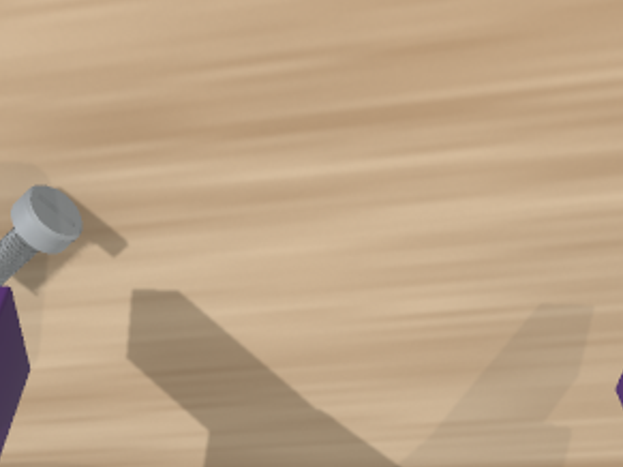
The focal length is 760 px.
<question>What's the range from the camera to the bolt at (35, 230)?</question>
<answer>4.8 inches</answer>
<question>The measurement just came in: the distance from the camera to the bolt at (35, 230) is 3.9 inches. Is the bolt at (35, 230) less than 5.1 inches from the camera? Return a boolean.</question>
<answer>True</answer>
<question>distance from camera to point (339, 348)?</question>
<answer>4.7 inches</answer>
